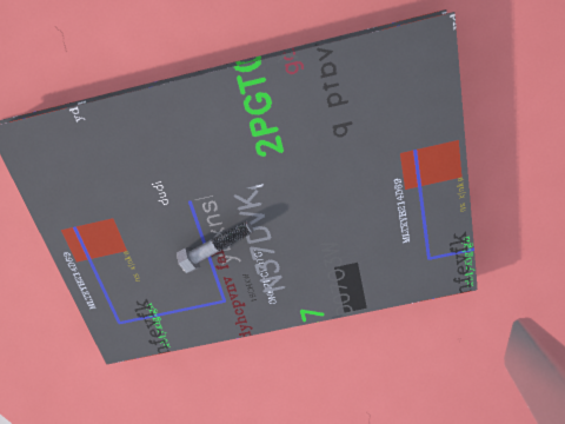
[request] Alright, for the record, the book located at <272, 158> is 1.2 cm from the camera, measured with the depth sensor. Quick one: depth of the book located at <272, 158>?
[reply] It looks closer to 20.1 cm, so I'd double-check that 1.2 cm.
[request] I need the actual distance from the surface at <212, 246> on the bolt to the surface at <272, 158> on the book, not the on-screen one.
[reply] Approx. 4.3 cm
